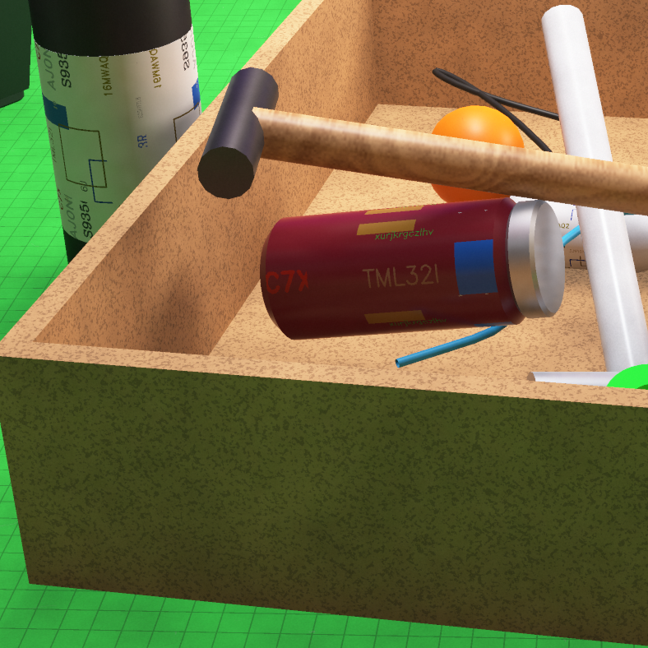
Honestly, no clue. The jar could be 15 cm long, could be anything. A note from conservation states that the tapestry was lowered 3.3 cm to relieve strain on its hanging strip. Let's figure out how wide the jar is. Just about 6.4 cm.
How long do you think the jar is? I'd say 15.6 cm.
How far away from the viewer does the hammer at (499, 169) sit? About 92 cm from the camera.
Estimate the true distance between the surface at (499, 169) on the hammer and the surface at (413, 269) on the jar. Looks like 6.6 cm.
